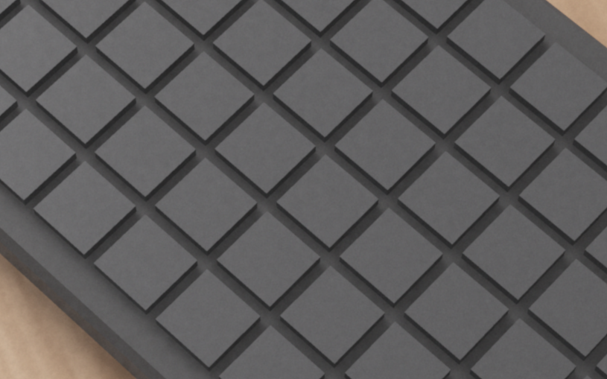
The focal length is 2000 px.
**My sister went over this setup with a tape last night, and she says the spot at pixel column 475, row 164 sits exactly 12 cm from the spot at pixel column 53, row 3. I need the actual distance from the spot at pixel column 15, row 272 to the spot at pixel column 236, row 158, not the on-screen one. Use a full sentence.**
The spot at pixel column 15, row 272 and the spot at pixel column 236, row 158 are 6.6 cm apart.

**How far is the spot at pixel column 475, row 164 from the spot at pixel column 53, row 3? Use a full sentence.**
The straight-line distance between the spot at pixel column 475, row 164 and the spot at pixel column 53, row 3 is 12 cm.

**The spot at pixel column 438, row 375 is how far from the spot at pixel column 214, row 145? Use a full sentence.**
The segment joining the spot at pixel column 214, row 145 and the spot at pixel column 438, row 375 has a length of 8.5 cm.

